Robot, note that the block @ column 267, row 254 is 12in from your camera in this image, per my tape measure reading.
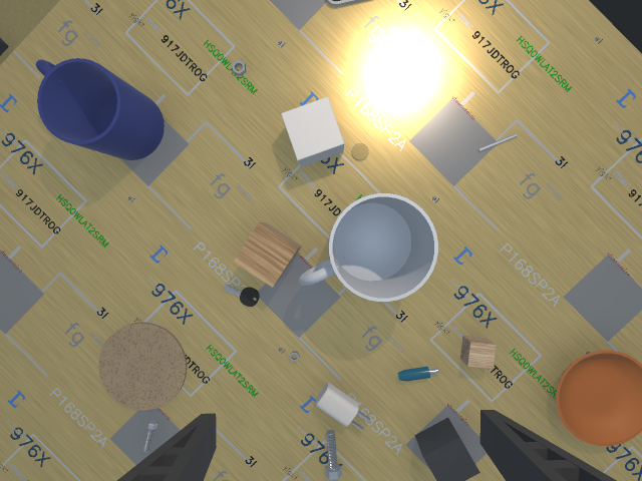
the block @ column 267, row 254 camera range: 12in
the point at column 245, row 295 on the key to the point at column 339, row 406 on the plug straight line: 4.6in
